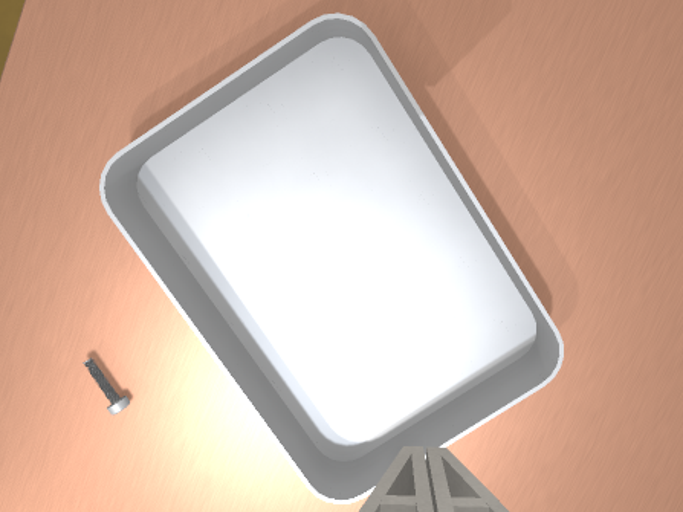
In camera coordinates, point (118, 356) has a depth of 44.7 cm.
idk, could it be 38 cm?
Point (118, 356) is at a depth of 44.7 cm.
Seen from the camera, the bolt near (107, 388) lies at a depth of 44.1 cm.
